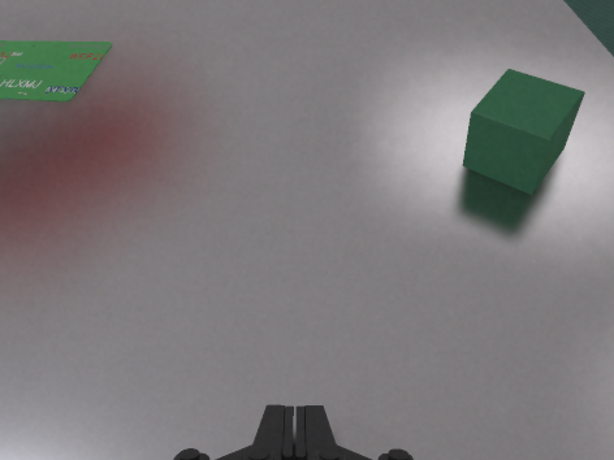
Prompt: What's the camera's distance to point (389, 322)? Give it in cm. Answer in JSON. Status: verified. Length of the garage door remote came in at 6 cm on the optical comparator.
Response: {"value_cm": 16.7}

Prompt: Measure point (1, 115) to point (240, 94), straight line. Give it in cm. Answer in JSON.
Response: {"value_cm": 13.2}

